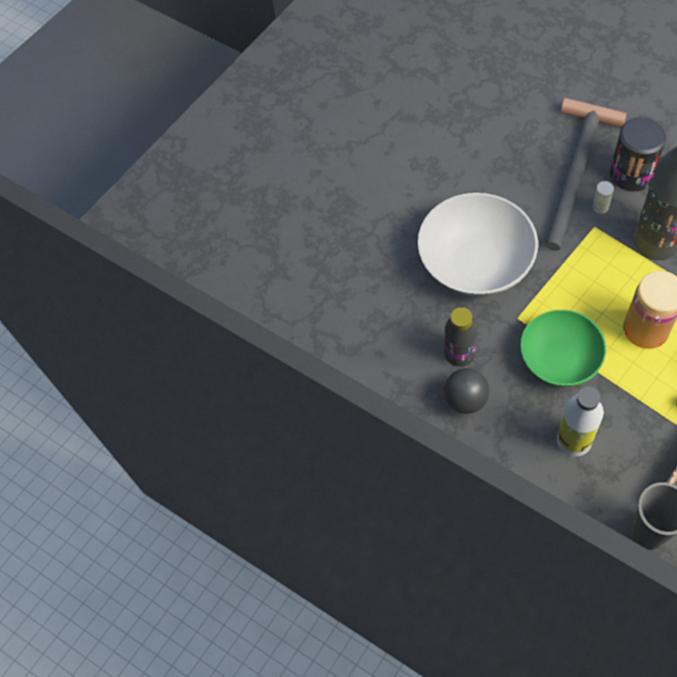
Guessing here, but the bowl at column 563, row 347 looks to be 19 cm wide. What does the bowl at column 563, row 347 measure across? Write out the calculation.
Distance ~ 144.7 cm
Endpoints: (521, 347), (606, 347)
Apparent size = 606 - 521 = 85 px
Focal length ~ 960 px
Physical size = distance * apparent size / focal length = 144.7 * 85 / 960 = 12.8 cm
